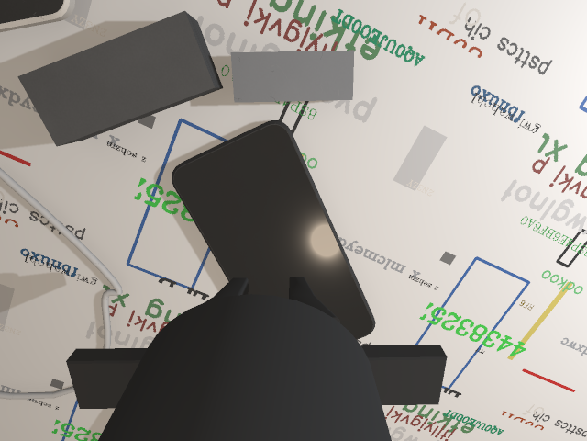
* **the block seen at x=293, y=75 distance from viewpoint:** 7 in
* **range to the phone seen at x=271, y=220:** 9 in
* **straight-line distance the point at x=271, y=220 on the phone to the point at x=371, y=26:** 5 in
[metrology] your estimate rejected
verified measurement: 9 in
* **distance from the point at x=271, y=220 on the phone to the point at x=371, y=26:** 9 in
